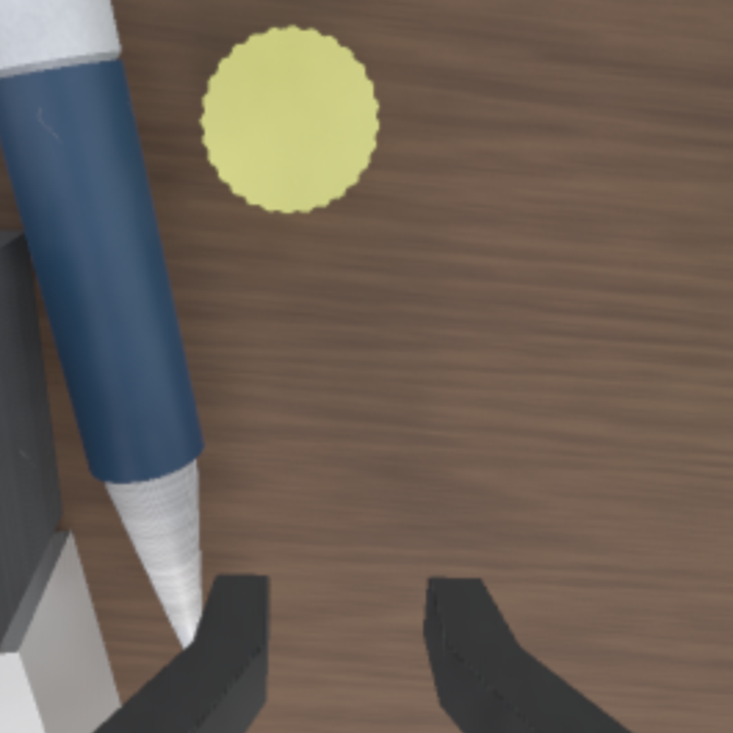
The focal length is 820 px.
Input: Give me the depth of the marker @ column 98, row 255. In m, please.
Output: 0.107 meters
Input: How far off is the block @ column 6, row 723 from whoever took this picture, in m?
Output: 0.113 meters
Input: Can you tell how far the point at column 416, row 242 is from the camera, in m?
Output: 0.13 meters
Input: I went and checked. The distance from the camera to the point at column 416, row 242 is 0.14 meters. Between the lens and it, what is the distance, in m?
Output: 0.14 meters
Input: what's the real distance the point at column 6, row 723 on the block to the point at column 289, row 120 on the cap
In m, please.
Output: 0.101 meters
